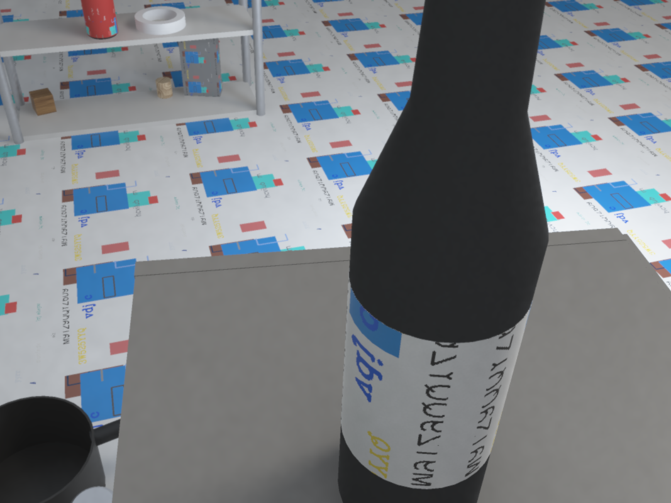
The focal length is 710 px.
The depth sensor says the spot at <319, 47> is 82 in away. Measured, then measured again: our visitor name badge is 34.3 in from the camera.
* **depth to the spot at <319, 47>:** 82 in
